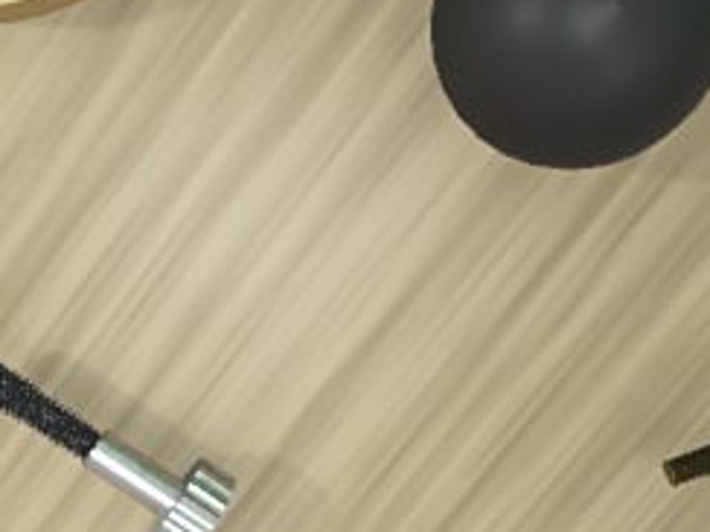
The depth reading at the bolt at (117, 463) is 0.249 m.
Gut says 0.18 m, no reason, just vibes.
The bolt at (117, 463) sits 0.249 m from the camera.
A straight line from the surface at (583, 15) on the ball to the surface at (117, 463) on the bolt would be 0.156 m long.
